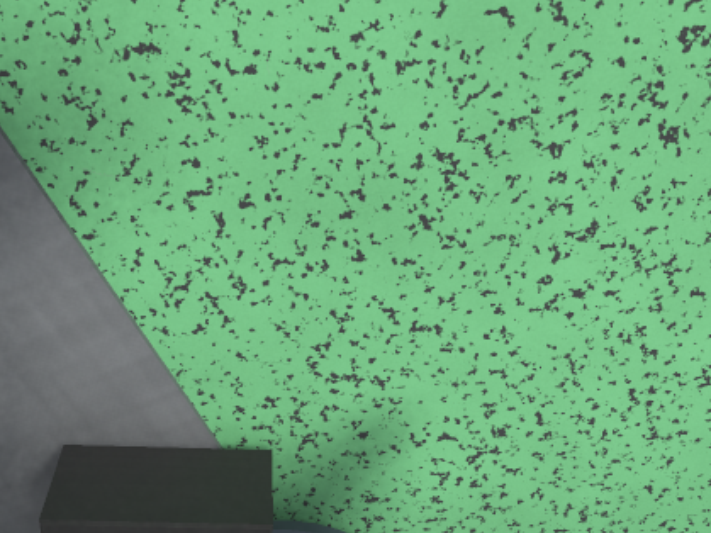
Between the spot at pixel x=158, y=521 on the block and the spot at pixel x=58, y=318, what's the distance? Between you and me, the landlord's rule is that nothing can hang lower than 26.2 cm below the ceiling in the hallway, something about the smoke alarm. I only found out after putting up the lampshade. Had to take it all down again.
~6.1 cm
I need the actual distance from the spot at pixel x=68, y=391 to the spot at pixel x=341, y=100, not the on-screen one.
~11.3 cm
